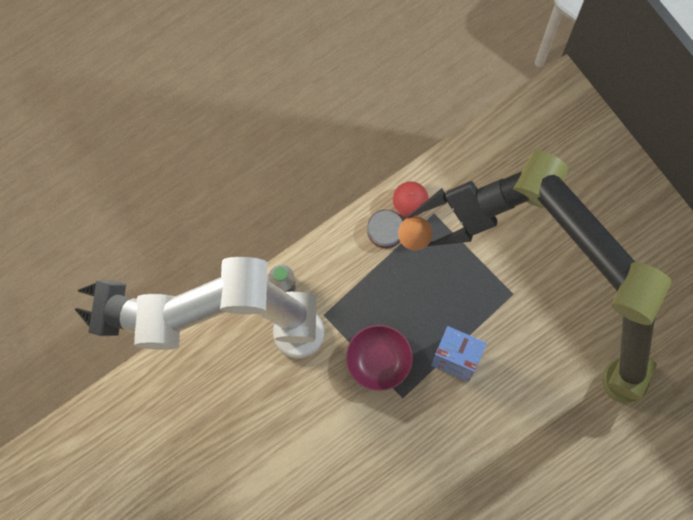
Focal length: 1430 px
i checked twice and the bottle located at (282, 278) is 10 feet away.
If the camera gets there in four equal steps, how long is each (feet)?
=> 2.5
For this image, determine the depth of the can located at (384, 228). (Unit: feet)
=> 10.4
